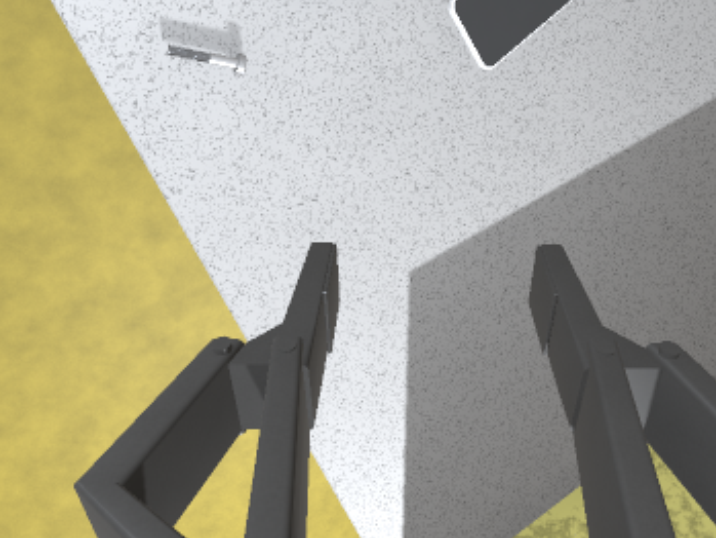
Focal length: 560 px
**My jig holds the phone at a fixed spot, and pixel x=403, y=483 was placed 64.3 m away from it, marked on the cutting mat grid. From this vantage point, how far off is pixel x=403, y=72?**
45.3cm

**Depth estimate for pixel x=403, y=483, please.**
It looks closer to 64.3cm, so I'd double-check that 64.3 m.

